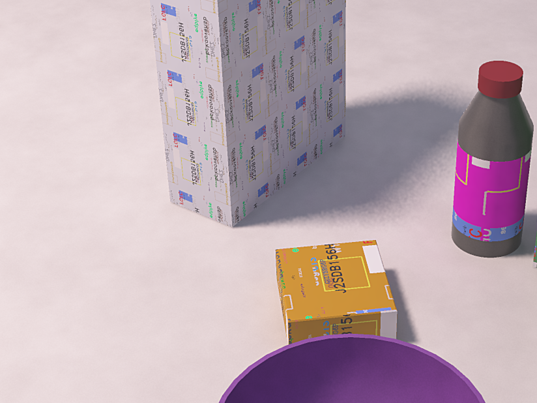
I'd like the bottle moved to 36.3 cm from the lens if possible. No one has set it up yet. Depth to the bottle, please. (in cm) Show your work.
Physical size ≈ 5.2 cm
Opposite edges: (456, 156), (530, 161)
Size in pixels = √((530 - 456)² + (161 - 156)²) = 74 px
Focal length ≈ 1110 px
Depth = focal length · physical size / size in pixels = 1110 · 5.2 / 74 = 78.0 cm
